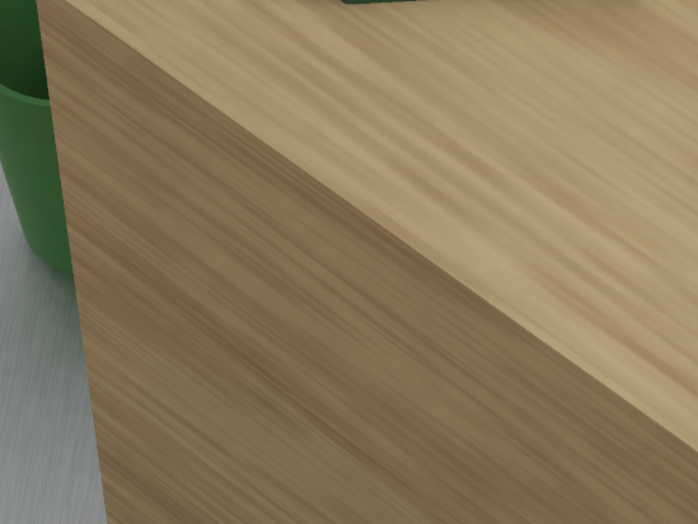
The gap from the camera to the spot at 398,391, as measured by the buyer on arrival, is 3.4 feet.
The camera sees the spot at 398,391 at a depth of 3.4 feet.
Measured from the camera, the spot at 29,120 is 4.1 feet away.
